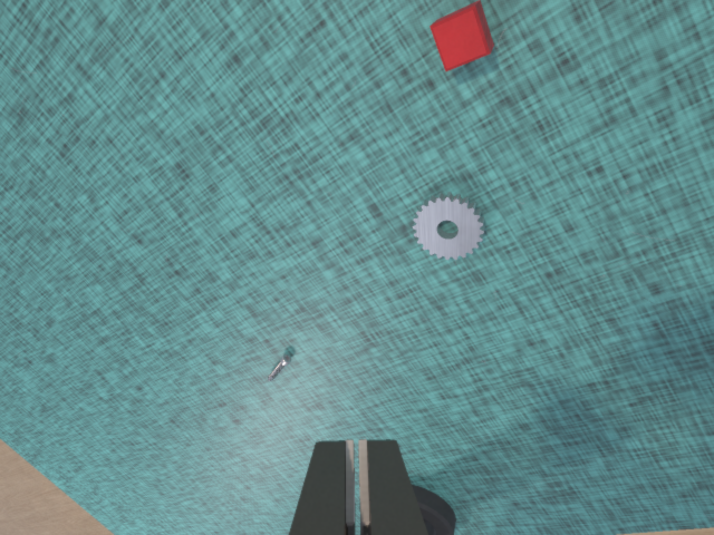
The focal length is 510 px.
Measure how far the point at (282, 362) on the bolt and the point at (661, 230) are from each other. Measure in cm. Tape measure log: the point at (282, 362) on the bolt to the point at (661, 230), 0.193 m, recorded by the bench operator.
It comes to 19.3 cm.
